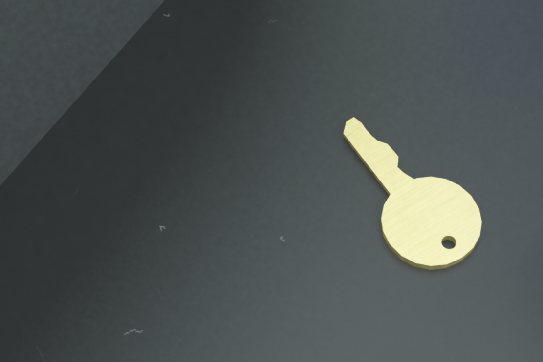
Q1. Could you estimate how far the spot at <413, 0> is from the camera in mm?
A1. ~233 millimeters.

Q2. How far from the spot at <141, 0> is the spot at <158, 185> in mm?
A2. ~68 millimeters.

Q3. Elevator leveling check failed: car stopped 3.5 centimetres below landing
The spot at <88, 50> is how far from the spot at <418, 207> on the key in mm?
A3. ~116 millimeters.

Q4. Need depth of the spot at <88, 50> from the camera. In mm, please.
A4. ~226 millimeters.

